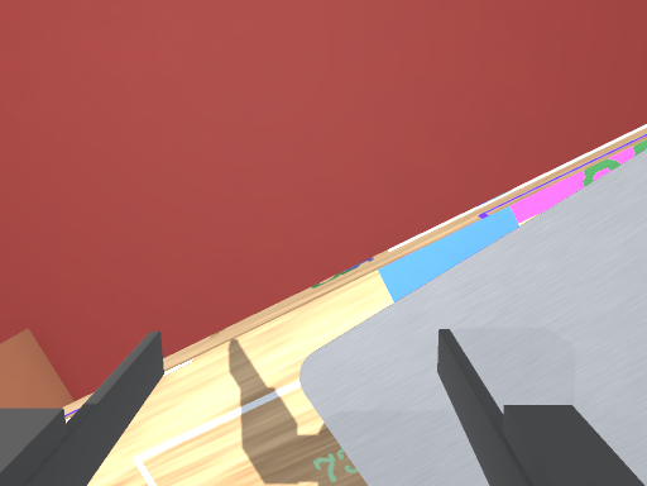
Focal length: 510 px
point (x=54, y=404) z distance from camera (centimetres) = 104.1
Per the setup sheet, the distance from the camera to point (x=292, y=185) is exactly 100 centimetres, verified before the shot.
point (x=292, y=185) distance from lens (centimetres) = 100
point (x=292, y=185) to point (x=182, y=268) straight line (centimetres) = 28.3
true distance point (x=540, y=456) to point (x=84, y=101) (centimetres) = 106.7
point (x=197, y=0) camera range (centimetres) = 94.1
